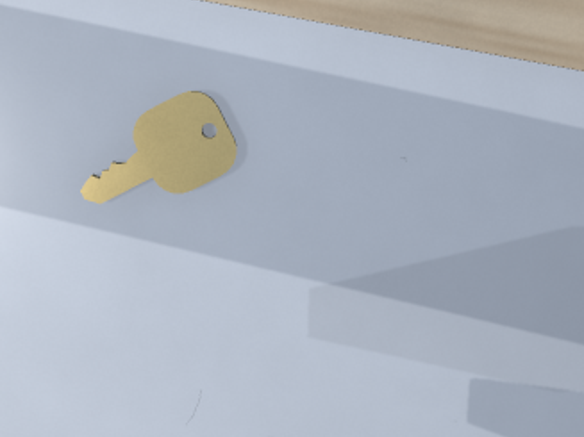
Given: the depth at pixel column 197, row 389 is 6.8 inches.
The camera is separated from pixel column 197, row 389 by 6.8 inches.
